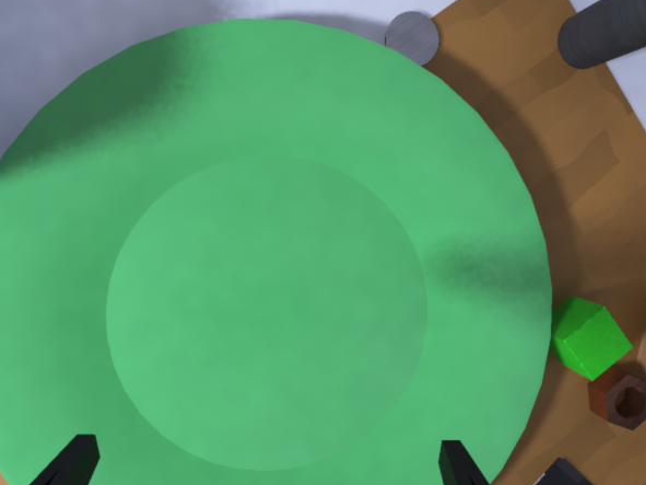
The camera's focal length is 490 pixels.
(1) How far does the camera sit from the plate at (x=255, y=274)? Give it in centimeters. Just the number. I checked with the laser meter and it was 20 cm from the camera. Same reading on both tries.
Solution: 20
